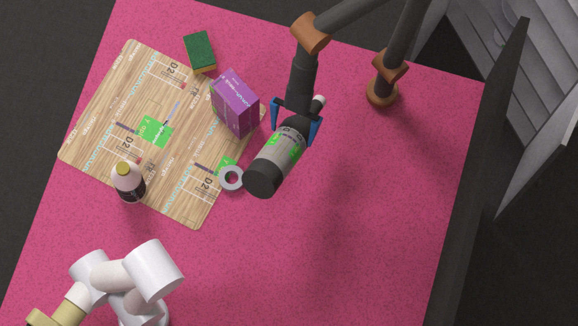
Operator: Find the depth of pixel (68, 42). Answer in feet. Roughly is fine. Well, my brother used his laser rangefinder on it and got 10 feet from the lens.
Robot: 10 feet.
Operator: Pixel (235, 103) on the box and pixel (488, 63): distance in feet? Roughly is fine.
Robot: 4 feet.
